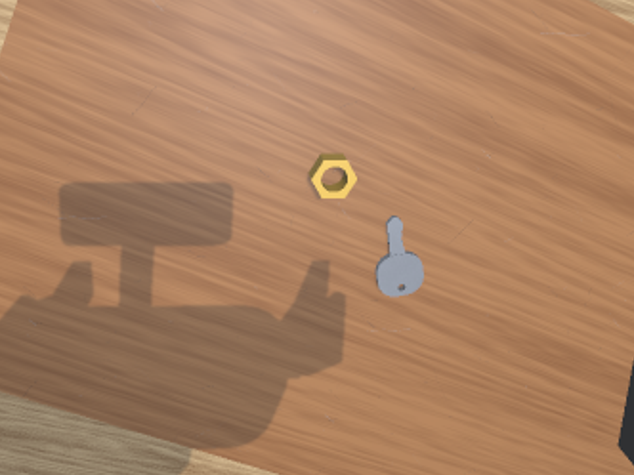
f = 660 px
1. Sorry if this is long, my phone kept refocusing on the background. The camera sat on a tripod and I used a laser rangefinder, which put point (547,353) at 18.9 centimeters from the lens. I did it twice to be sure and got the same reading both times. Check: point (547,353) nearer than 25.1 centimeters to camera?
Yes.
